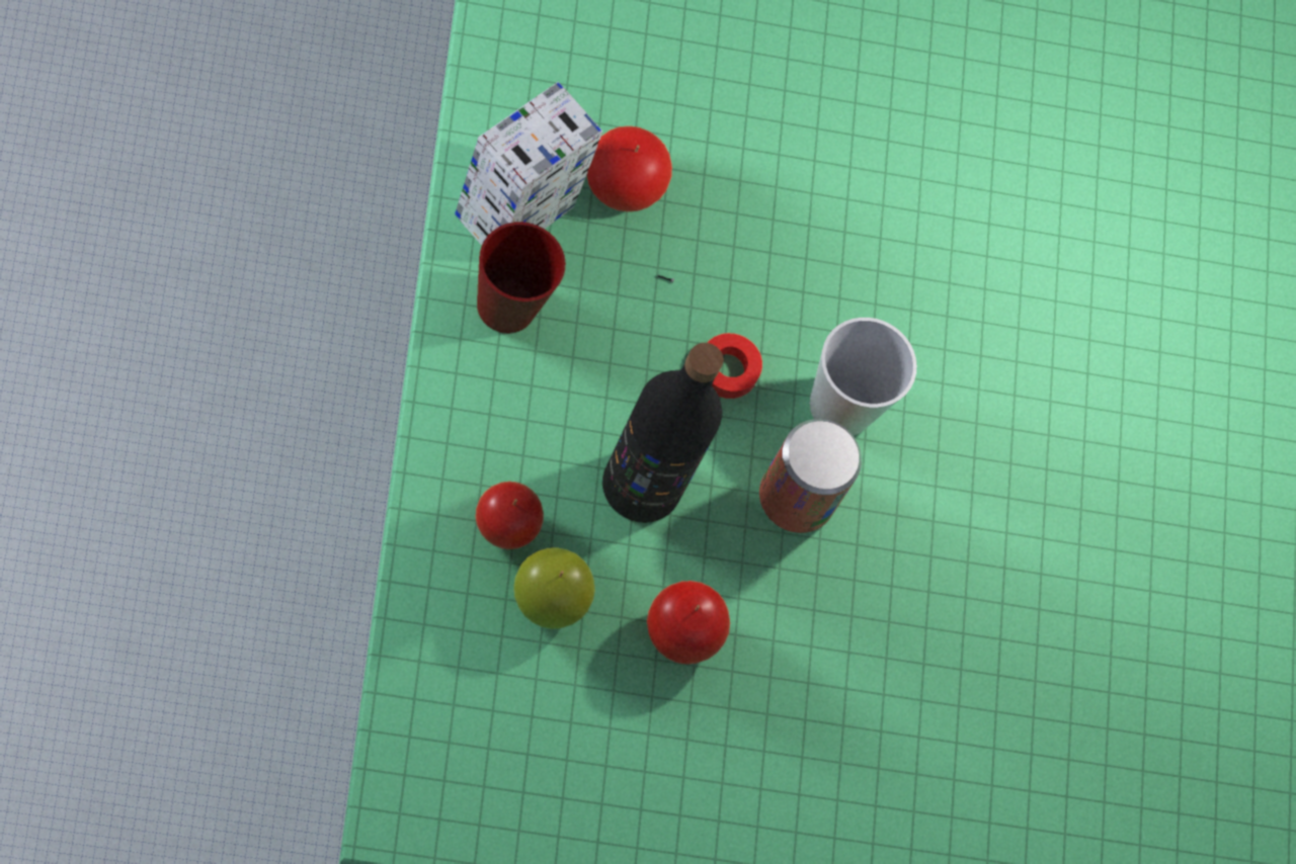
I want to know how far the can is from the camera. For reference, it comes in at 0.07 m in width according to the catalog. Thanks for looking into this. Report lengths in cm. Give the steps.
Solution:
Physical size ≈ 7.0 cm (your figure)
Opposite edges: (776, 454), (843, 497)
Size in the image = sqrt((843 - 776)^2 + (497 - 454)^2) = 80 px
Focal length ≈ 3460 px
Depth = focal length * physical size / size in the image = 3460 * 7.0 / 80 = 302.8 cm
